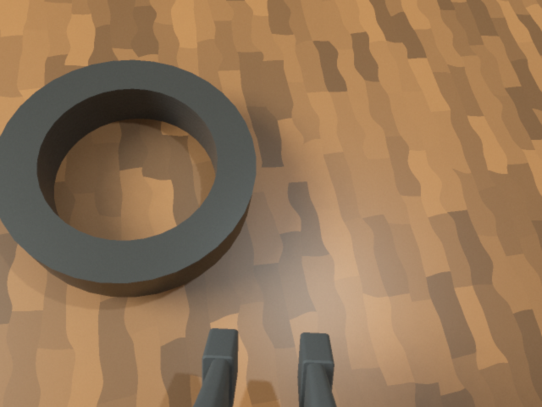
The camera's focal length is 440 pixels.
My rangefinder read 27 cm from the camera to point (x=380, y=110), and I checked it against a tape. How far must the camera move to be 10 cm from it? 17 cm
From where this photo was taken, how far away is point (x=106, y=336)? 19.6 cm
